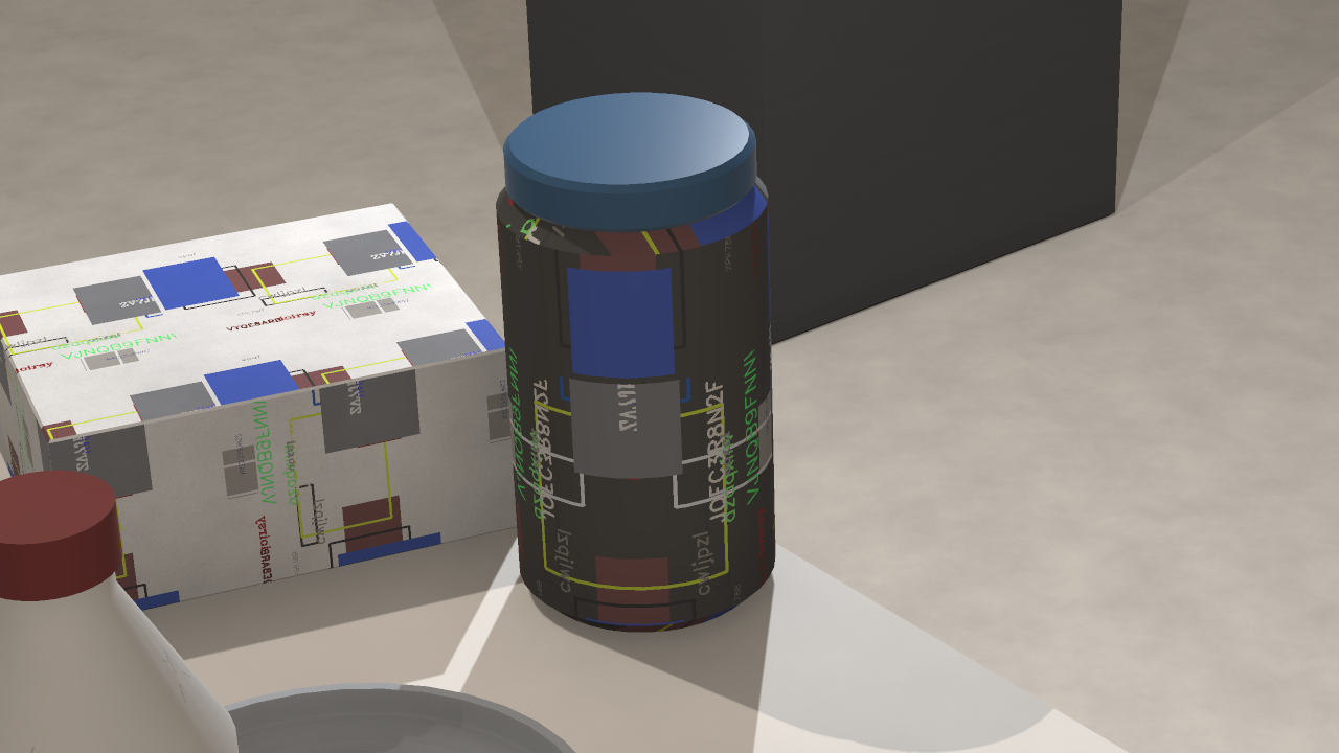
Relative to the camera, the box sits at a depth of 93 centimeters.
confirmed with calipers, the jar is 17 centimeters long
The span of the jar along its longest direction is 17 centimeters.
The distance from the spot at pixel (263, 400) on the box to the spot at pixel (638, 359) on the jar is 13 centimeters.
